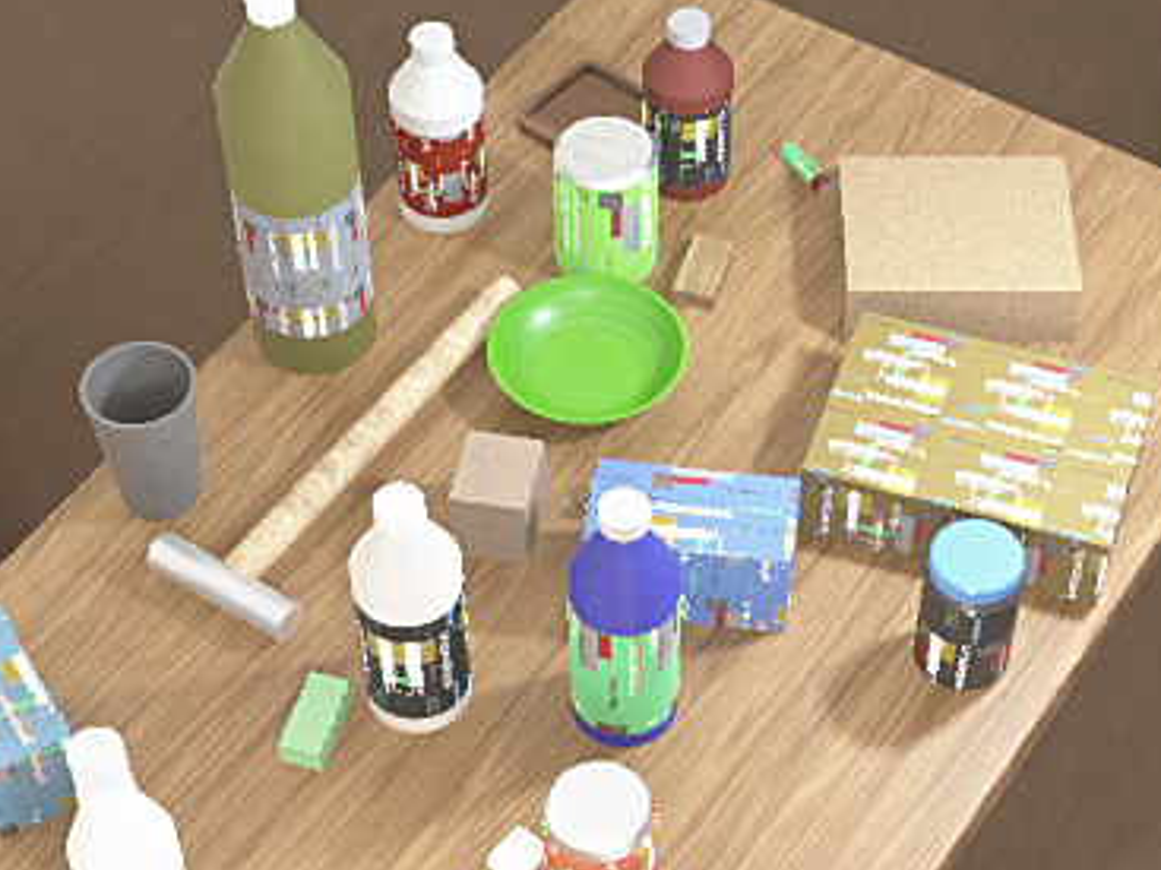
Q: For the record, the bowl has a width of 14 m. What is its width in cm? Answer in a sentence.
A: About 14cm, going by the photo. Is 14 m a typo?
